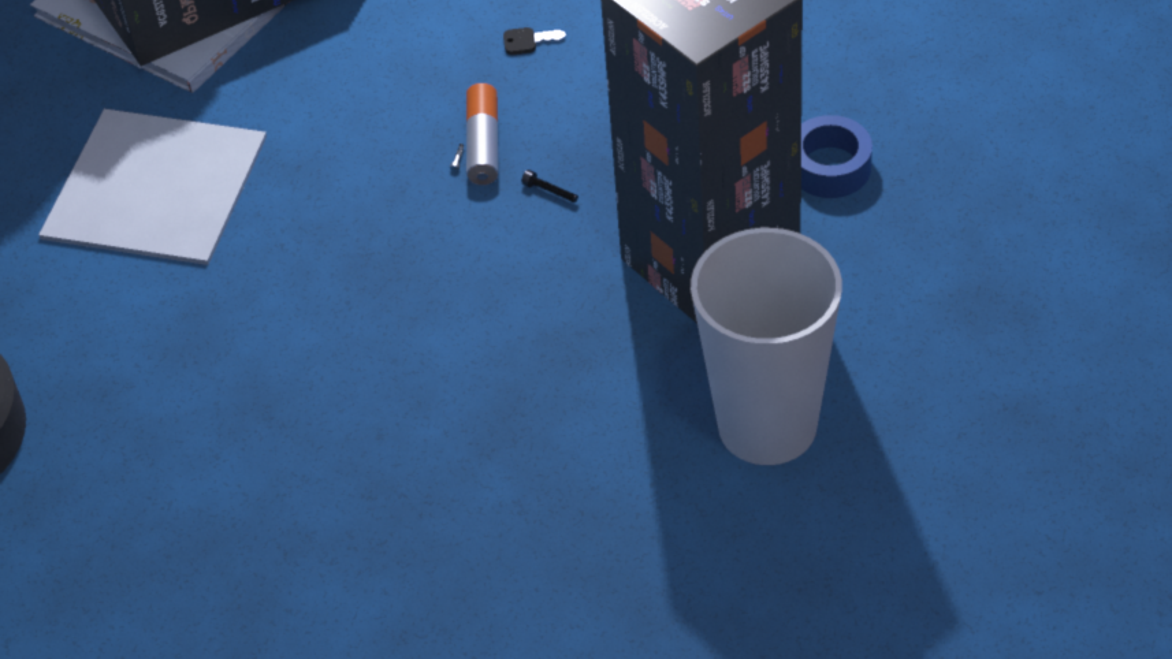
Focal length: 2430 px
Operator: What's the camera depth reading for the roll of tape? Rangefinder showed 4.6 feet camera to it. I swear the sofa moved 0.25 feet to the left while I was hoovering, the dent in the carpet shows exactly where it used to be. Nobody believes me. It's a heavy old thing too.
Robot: The answer is 4.6 feet.
